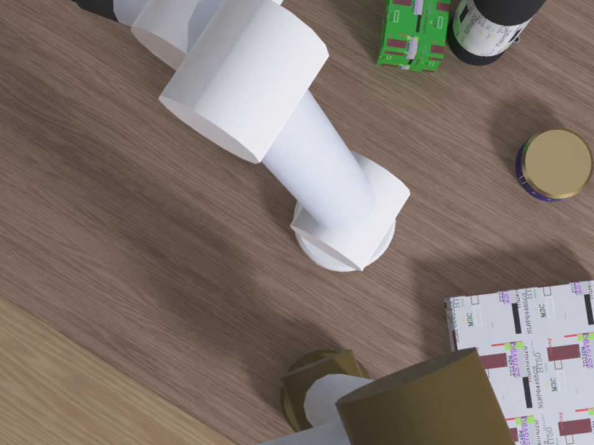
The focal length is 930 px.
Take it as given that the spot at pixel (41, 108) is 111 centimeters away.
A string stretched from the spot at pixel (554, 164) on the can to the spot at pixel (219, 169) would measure 39 centimeters.
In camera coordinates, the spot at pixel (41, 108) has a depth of 111 centimeters.
